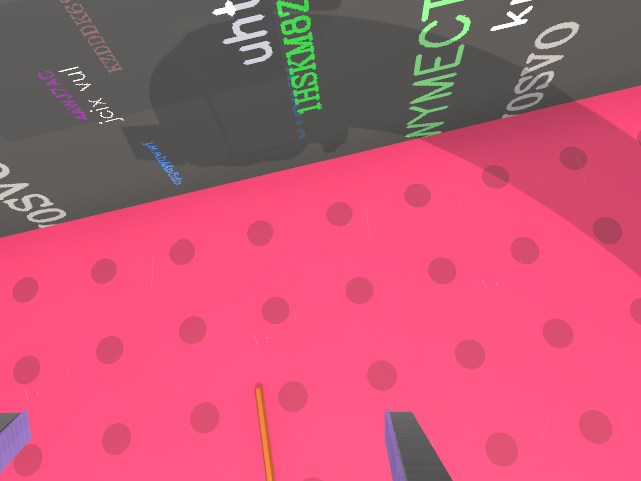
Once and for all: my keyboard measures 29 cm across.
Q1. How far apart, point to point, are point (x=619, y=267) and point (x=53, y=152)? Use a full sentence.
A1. The direct distance between point (x=619, y=267) and point (x=53, y=152) works out to 35.3 cm.

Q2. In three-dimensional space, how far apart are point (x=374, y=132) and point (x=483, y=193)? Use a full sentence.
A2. As the crow flies, point (x=374, y=132) to point (x=483, y=193) is 8.6 cm.

